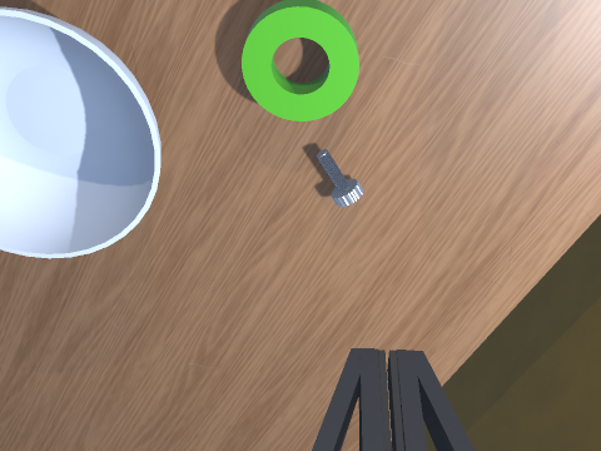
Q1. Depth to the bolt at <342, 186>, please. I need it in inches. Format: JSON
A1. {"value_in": 16.3}

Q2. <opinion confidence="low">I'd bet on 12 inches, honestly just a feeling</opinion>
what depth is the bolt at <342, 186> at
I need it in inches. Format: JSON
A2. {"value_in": 16.3}

